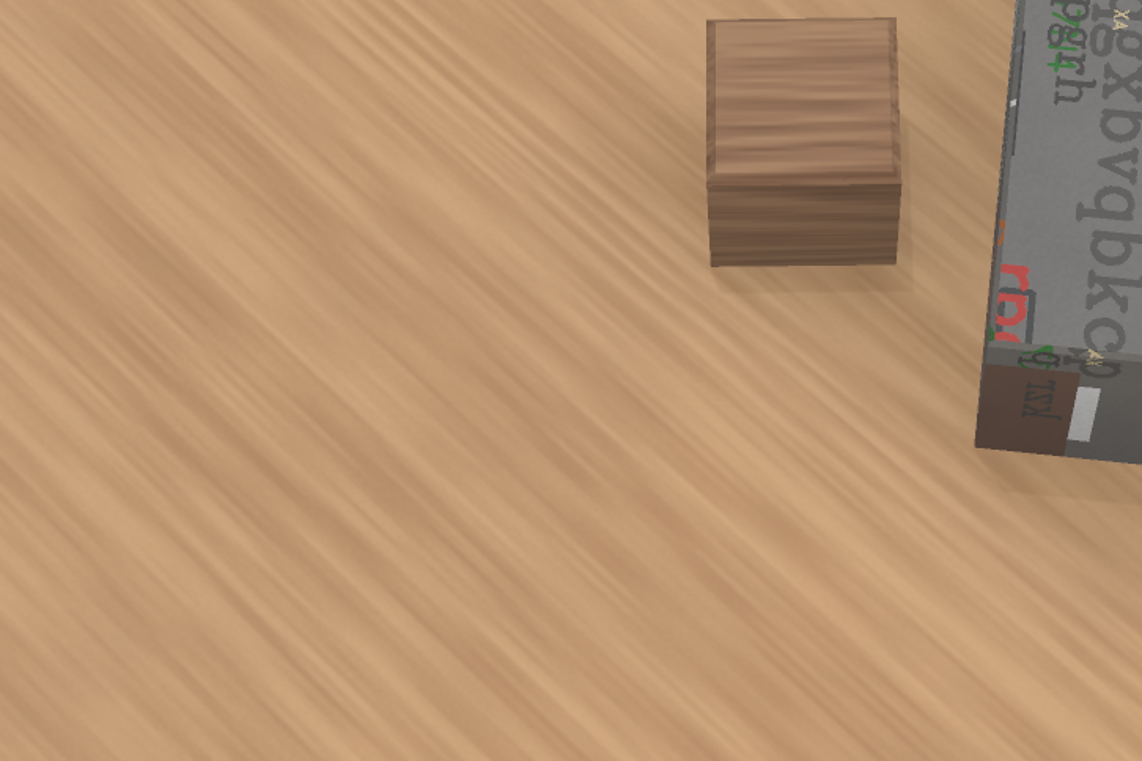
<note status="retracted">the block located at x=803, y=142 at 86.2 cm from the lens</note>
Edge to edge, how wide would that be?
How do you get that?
Depth: about 44.7 cm
Edge pixels: (706, 143), (898, 141)
Apparent size = sqrt((898 - 706)^2 + (143 - 141)^2) = 192 px
Focal length: about 2970 px
Real size = depth * apparent size / focal length = 44.7 * 192 / 2970 = 2.9 cm
